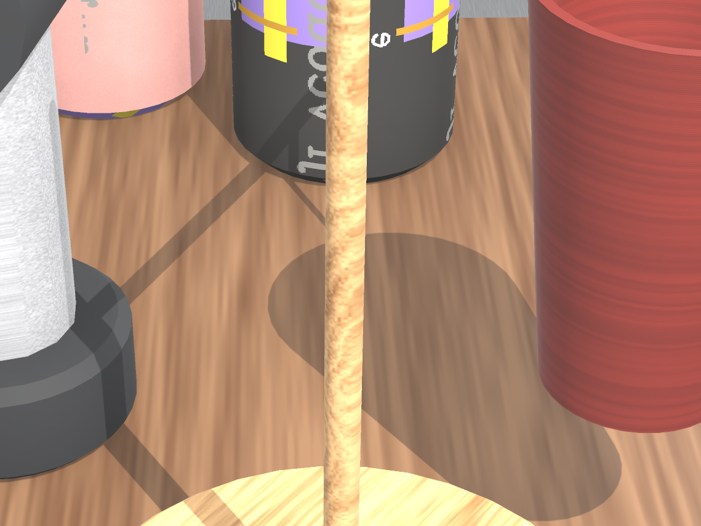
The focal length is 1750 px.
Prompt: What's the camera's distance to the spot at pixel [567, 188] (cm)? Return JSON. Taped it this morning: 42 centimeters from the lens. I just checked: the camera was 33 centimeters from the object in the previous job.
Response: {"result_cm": 42}

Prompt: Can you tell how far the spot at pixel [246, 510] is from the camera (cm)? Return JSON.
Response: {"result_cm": 50.5}

